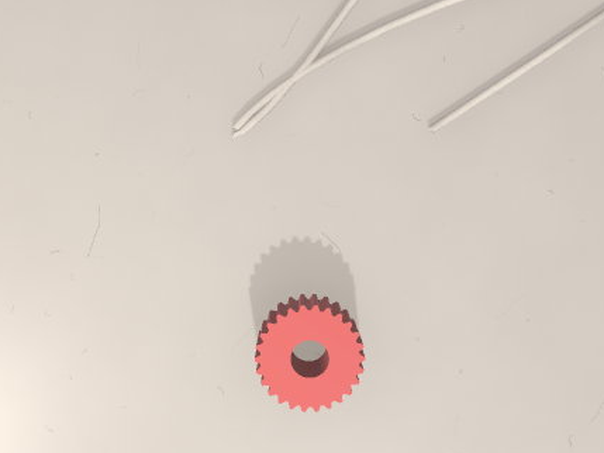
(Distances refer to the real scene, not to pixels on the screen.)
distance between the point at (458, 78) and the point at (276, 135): 7 centimetres
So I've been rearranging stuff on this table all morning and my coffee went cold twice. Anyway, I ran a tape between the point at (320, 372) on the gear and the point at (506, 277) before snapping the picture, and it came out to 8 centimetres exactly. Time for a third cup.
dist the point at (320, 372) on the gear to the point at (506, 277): 8 centimetres
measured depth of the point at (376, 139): 27 centimetres
